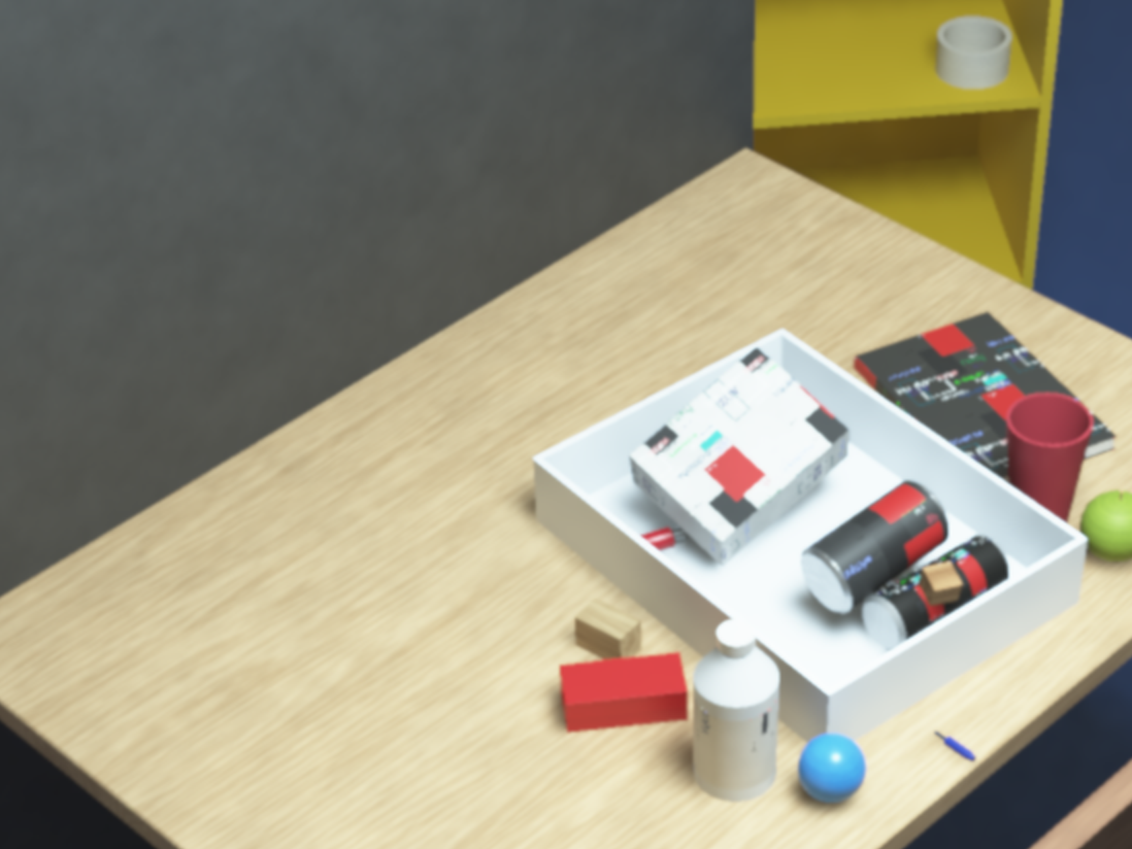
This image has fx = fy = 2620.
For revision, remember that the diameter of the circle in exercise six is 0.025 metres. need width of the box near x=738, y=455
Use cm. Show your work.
Depth ~ 235.4 cm
Edge pixels: (670, 515), (809, 393)
Apparent size = sqrt((809 - 670)**2 + (515 - 393)**2) = 185 px
Actual size = depth * apparent size / focal length = 235.4 * 185 / 2620 = 16.6 cm
